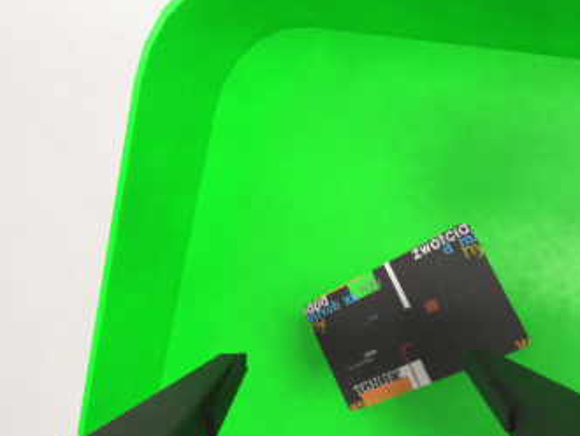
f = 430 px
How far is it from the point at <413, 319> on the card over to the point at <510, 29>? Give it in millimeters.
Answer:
roughly 112 millimeters
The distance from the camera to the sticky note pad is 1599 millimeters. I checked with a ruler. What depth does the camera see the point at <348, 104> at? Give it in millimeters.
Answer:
roughly 196 millimeters
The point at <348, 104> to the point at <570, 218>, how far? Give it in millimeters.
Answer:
roughly 102 millimeters
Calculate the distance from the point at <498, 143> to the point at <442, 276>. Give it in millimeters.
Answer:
roughly 56 millimeters
